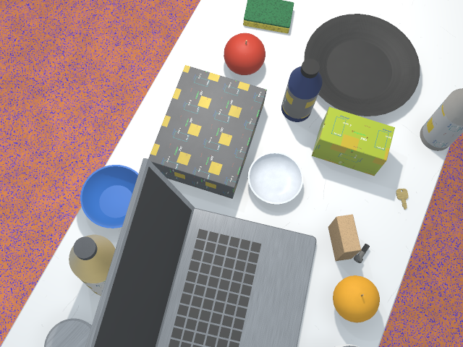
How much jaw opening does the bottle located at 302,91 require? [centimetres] ~5.5 cm.
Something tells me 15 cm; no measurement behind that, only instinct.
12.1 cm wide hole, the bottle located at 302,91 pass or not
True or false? True.
